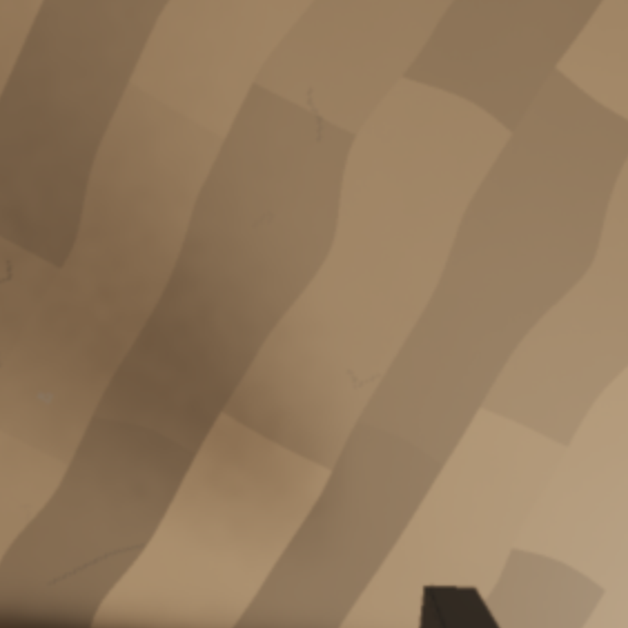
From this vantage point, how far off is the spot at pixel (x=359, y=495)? 0.154 metres
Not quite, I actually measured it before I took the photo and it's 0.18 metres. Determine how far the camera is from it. 0.18 metres
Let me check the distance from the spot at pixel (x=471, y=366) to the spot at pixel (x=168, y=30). 0.091 metres
